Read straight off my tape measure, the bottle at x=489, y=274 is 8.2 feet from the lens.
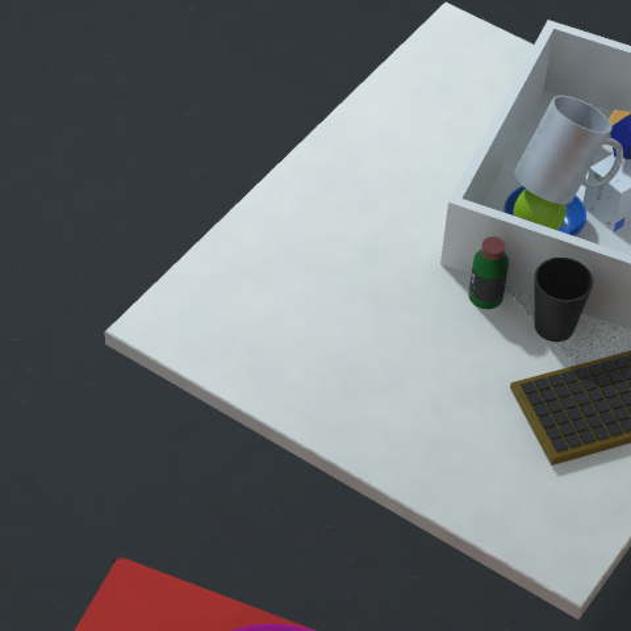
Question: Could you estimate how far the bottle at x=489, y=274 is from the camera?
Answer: 8.2 feet

